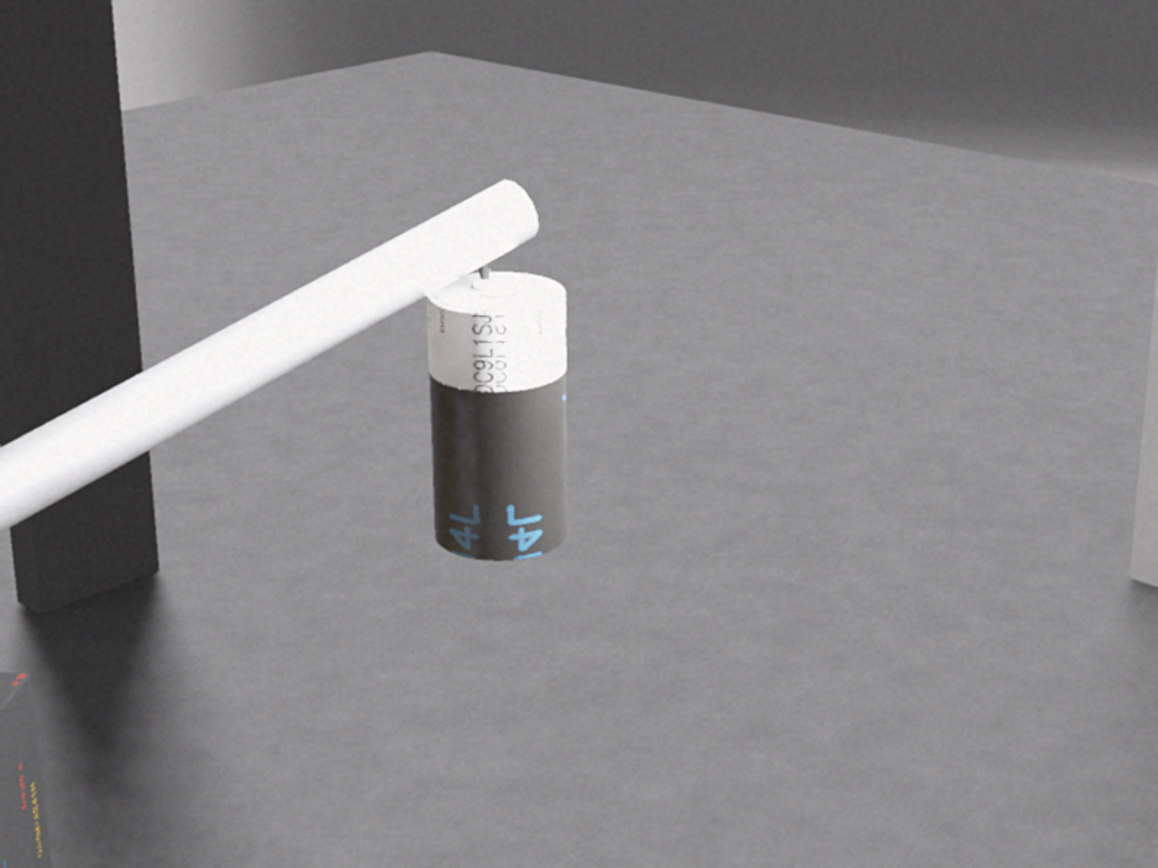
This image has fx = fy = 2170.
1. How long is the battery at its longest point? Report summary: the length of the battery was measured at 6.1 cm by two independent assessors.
6.1 cm
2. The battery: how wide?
2.8 cm
